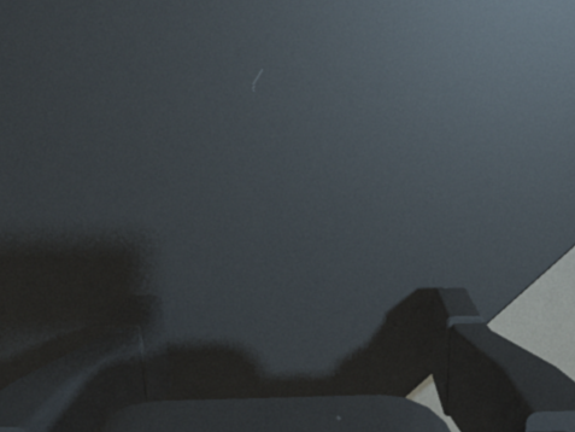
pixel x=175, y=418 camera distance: 7.4 cm
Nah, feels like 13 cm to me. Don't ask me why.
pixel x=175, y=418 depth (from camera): 7.4 cm
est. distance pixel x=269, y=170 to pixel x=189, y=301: 4.1 cm
